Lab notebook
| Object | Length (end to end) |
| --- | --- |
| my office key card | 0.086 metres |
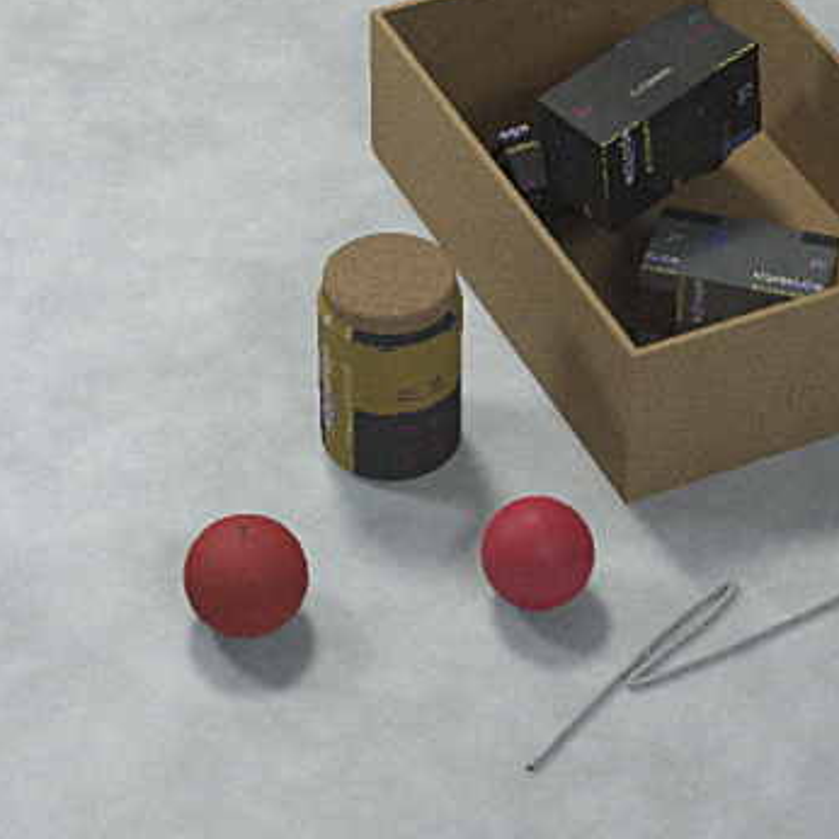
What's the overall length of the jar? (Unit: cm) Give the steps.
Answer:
Depth ≈ 193.5 cm
Endpoints: (390, 233), (390, 481)
Span in the image = 481 - 233 = 248 px
Focal length ≈ 3200 px
Physical span = depth · span in the image / focal length = 193.5 · 248 / 3200 = 15.0 cm
